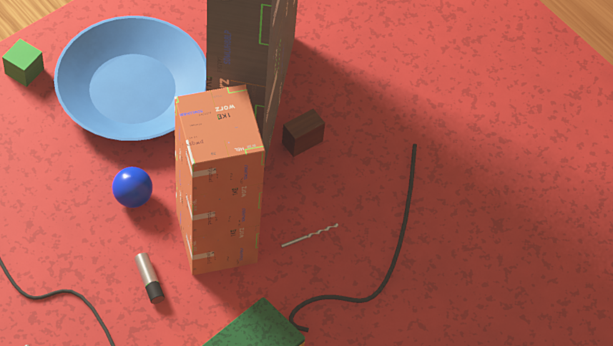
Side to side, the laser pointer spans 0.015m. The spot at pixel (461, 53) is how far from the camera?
1.65m
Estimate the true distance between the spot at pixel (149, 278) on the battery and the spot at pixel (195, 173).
0.17m
